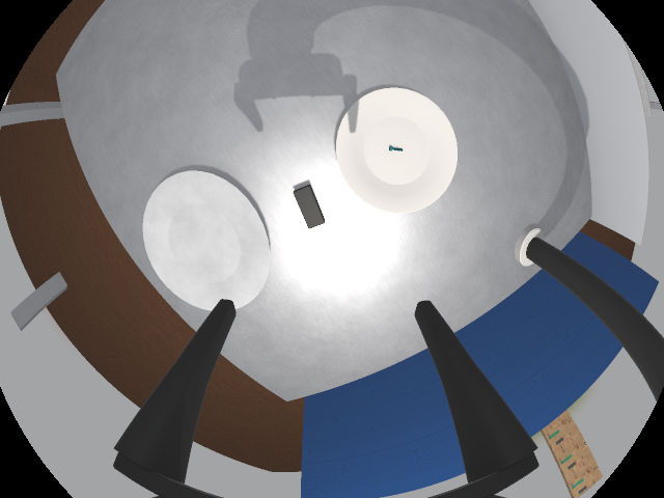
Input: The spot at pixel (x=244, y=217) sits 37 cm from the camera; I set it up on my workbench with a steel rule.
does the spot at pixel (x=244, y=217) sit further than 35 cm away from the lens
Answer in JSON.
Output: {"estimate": true}
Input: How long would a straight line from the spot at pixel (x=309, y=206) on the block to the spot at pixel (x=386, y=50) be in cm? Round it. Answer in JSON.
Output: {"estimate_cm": 32}
